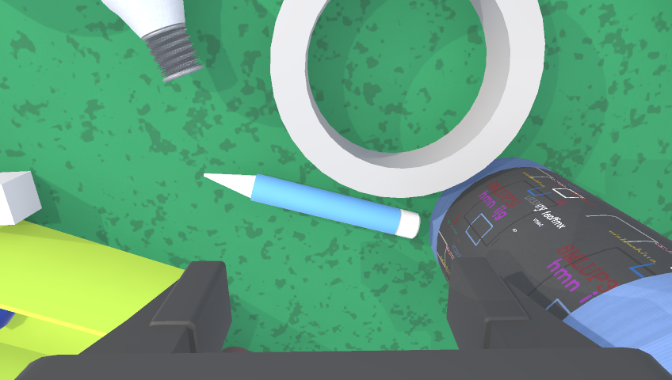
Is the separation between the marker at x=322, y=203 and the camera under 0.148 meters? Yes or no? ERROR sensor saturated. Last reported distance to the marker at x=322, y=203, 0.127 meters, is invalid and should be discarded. no
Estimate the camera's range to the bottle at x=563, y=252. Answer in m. 0.118
